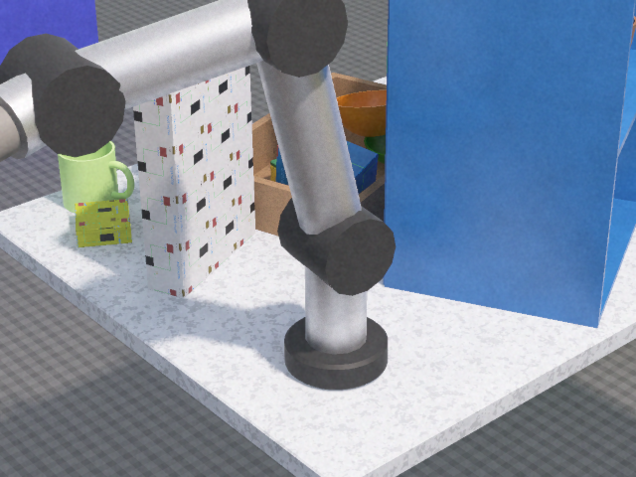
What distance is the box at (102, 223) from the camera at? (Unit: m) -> 1.84 metres
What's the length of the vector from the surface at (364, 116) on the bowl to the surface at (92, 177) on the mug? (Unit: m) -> 0.41 metres
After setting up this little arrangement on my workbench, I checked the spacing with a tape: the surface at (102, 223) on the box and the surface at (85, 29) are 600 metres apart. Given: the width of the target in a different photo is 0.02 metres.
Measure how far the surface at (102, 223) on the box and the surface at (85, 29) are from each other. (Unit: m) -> It looks closer to 2.55 metres, so I'd double-check that 600 metres.
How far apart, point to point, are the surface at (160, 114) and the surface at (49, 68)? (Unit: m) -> 0.33 metres
